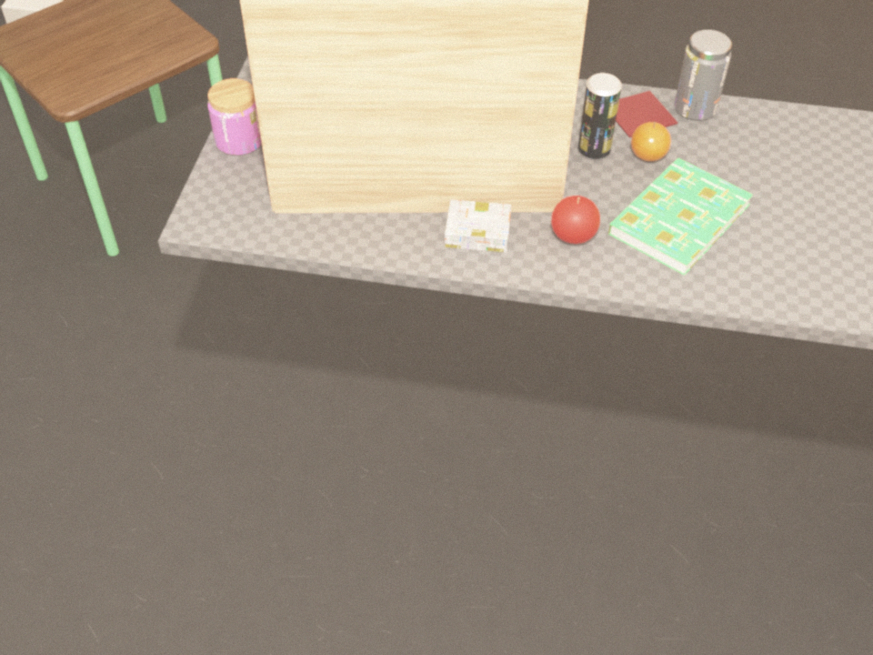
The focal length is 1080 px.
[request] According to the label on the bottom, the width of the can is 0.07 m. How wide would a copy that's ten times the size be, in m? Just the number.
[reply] 0.7
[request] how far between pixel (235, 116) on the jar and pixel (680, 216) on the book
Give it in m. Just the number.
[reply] 0.92
